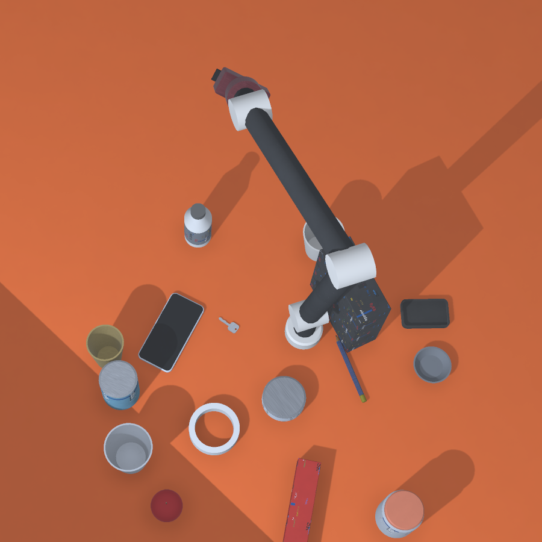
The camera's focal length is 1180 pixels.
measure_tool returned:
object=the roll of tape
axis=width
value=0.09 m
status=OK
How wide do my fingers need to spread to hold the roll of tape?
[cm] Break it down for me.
Real size ≈ 9.0 cm (given)
No estimate is needed, so the answer is 9.0 cm.
